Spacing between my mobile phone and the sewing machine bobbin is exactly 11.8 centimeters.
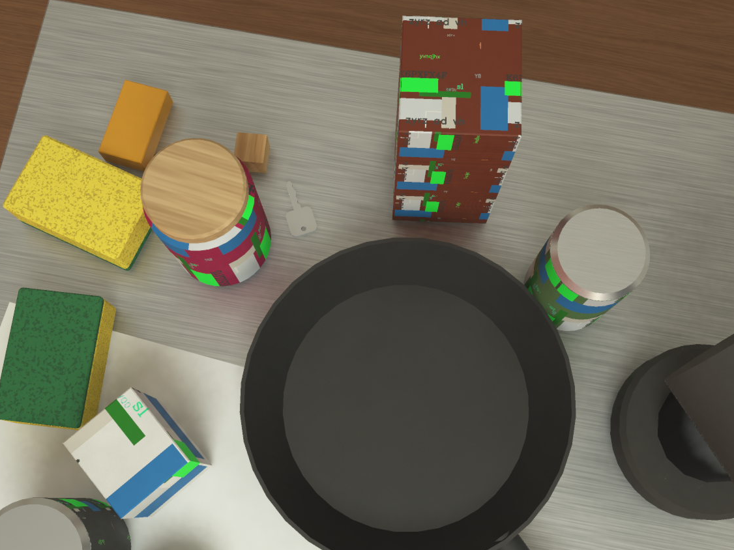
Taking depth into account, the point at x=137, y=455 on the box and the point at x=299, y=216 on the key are 23.2 centimeters apart.
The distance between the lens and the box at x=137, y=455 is 62.1 centimeters.
